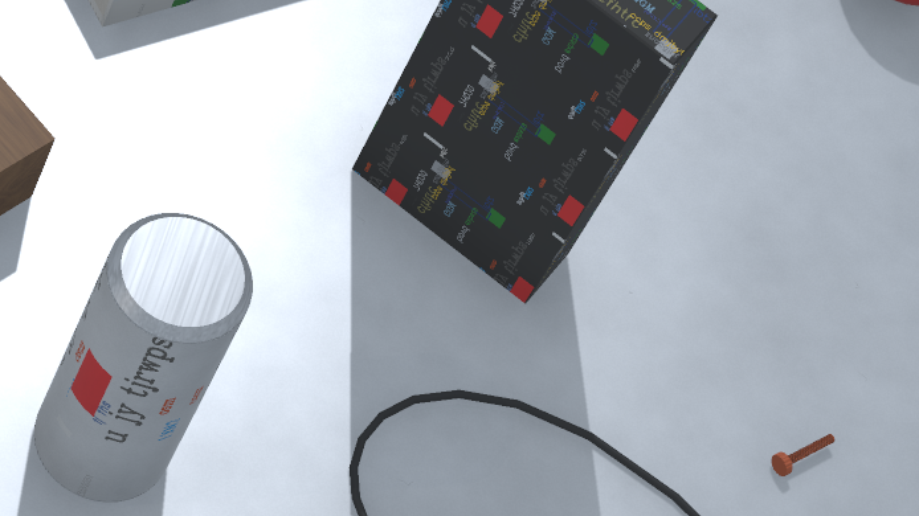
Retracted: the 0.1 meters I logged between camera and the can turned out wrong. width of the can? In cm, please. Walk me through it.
Depth ≈ 145.7 cm
Endpoints: (77, 325), (206, 390)
Apparent size = √((206 − 77)² + (390 − 325)²) = 144 px
Focal length ≈ 4040 px
Actual size = depth × apparent size ÷ focal length = 145.7 × 144 ÷ 4040 = 5.2 cm
